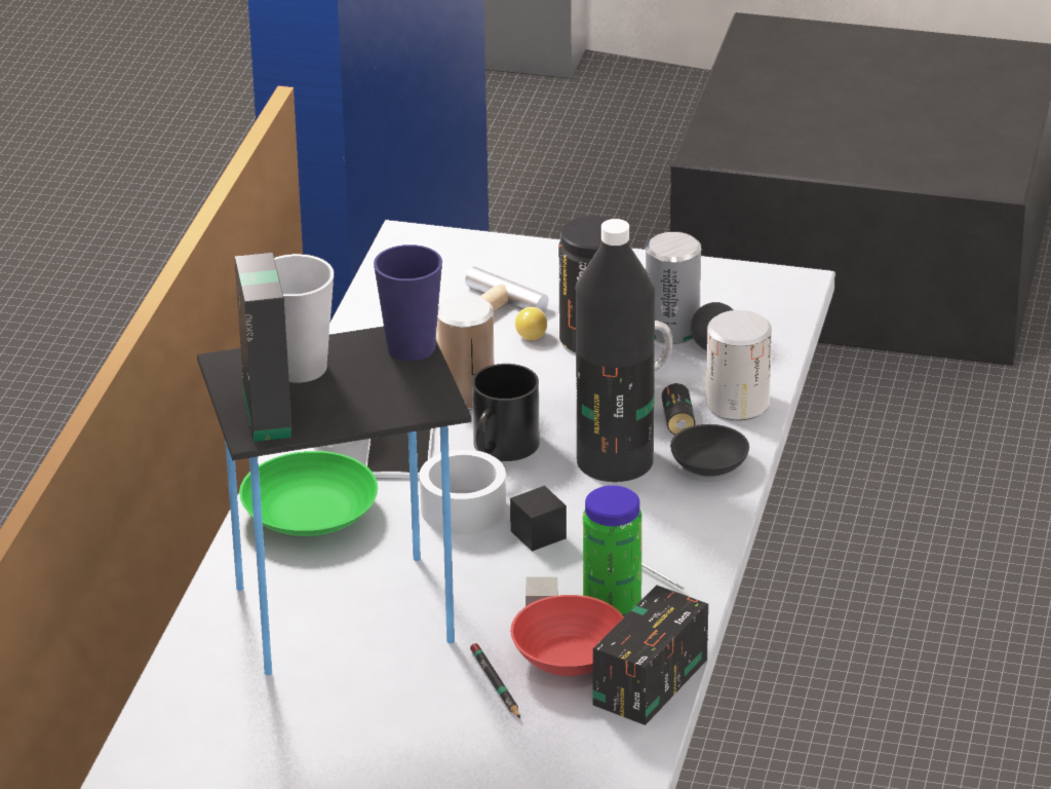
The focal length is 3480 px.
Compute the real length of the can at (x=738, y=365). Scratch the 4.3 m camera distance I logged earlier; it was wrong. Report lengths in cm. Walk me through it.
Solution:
Depth ≈ 402.5 cm
Edges: (738, 419), (740, 310)
Size in the image = √((740 − 738)² + (419 − 310)²) = 109 px
True size = depth × size in the image / focal length = 402.5 × 109 / 3480 = 12.6 cm
